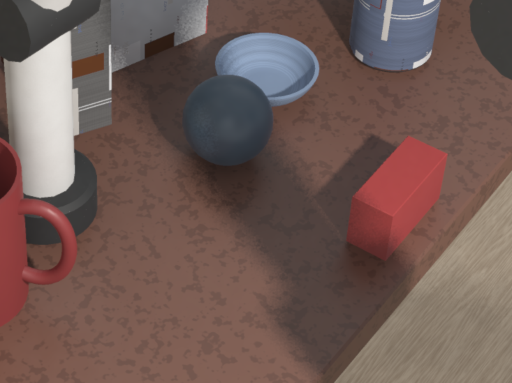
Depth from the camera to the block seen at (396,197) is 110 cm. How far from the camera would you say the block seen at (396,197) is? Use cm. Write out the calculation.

Distance from the camera ≈ 110.0 cm (as stated)
Answer: 110.0 cm
